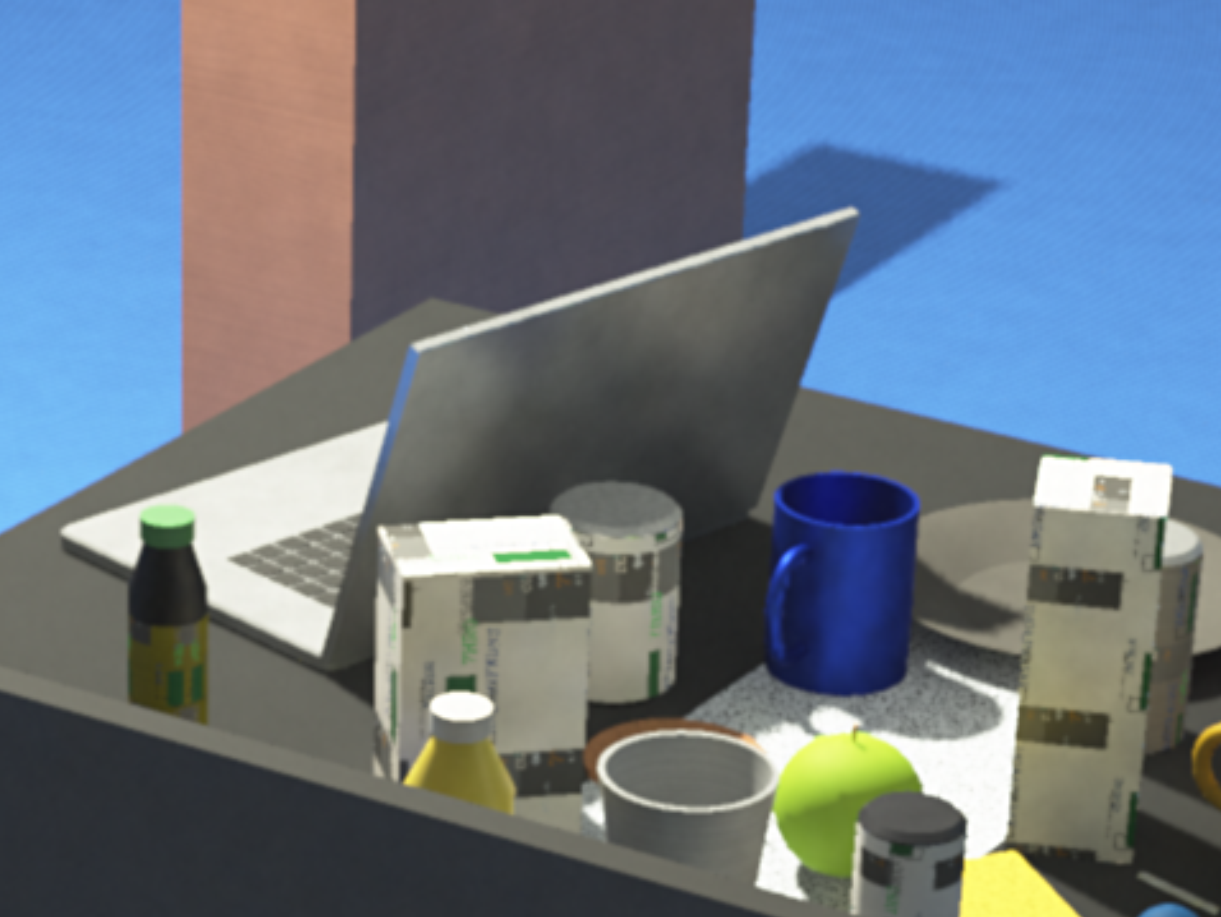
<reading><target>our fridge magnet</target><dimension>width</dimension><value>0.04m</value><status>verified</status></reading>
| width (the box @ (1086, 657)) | 0.07m |
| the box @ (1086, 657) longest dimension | 0.21m |
